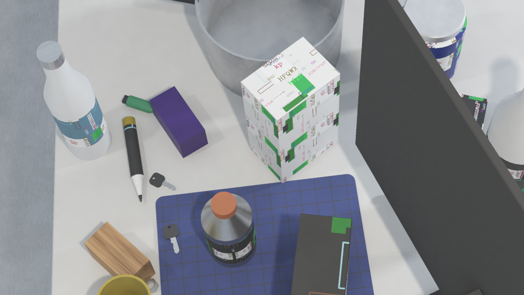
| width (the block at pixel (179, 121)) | 44 mm |
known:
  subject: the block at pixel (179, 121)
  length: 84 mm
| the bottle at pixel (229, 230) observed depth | 1079 mm |
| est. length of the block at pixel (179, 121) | 84 mm |
